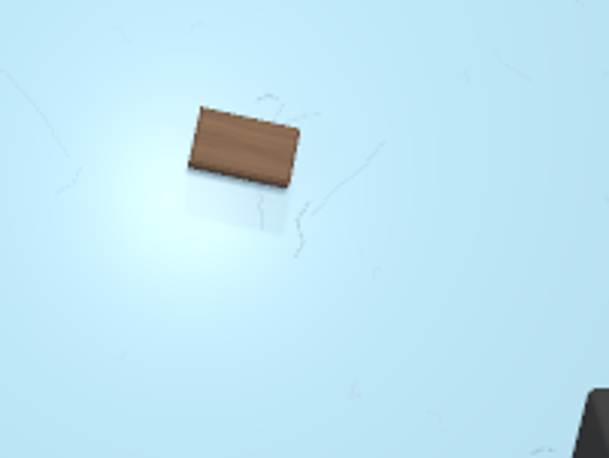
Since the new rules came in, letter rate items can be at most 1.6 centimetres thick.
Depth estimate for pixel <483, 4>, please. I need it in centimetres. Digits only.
27.8
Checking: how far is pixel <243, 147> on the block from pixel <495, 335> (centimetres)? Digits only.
9.6
